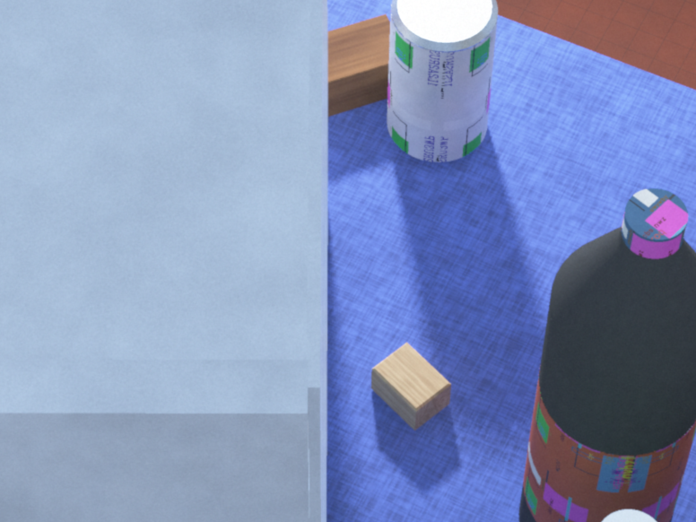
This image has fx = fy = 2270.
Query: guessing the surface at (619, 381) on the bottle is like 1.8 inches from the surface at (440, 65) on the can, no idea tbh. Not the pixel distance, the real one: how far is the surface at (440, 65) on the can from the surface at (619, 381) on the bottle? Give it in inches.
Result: 13.1
